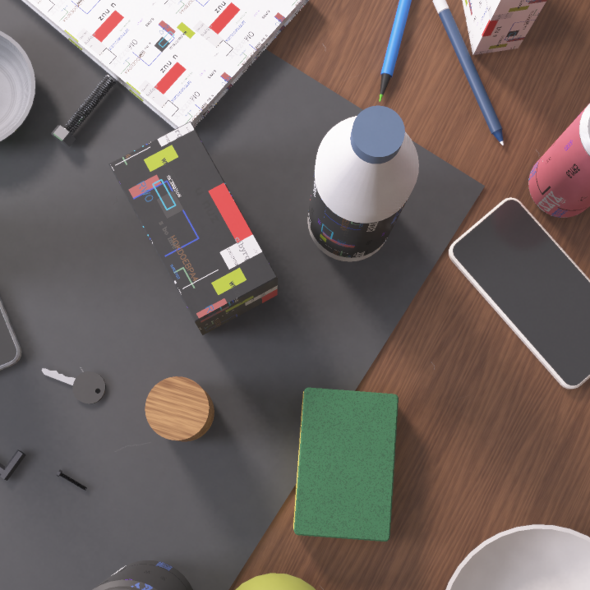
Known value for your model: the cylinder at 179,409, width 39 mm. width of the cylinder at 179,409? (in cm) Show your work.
Physical size = 3.9 cm (as stated)
So the width is 3.9 cm.
